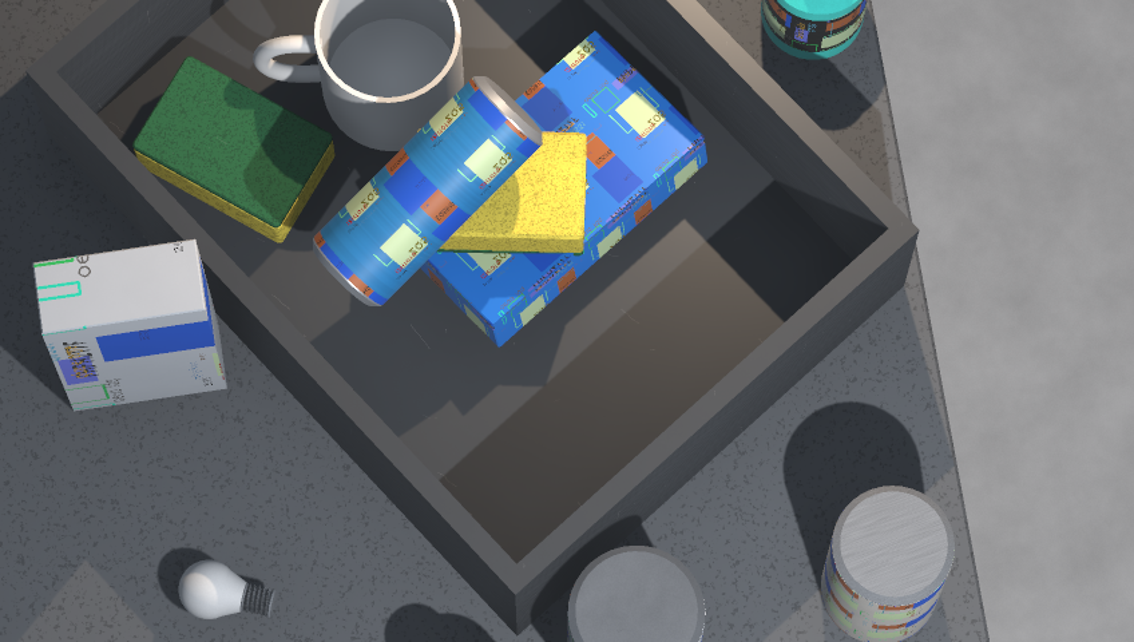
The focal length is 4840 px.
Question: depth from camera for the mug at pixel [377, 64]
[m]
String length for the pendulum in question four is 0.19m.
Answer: 2.79m

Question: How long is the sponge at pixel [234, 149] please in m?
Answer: 0.1m

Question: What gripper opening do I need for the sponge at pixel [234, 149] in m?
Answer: 0.07m

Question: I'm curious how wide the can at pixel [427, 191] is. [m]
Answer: 0.05m

